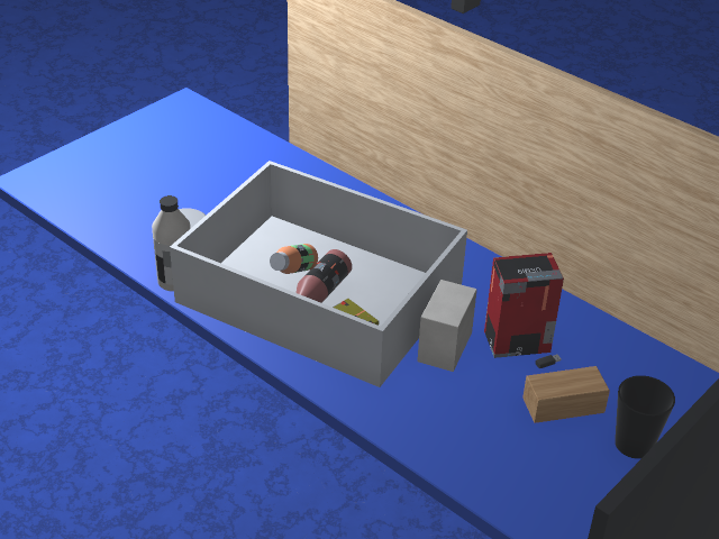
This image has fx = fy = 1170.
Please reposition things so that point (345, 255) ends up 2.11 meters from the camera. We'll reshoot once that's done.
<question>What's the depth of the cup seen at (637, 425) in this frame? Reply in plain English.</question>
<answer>1.69 meters or so.</answer>
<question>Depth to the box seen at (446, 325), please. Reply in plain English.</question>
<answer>It's 1.82 meters away.</answer>
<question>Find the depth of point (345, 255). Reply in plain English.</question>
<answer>Looks like 2.02 meters.</answer>
